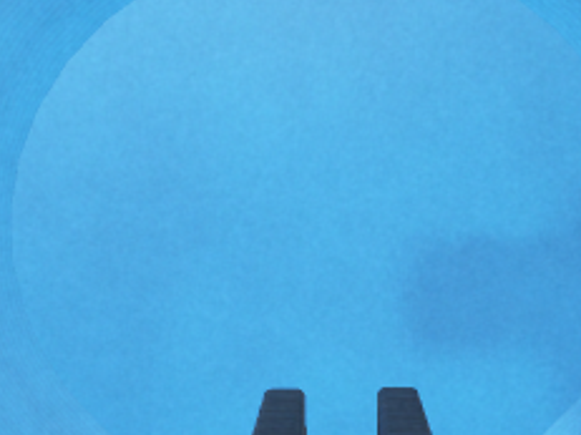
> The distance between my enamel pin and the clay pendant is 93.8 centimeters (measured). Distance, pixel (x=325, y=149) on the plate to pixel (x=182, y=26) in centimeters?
3.5
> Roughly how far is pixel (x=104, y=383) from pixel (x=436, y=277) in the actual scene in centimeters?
7.4
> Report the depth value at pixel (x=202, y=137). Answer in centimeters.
15.1
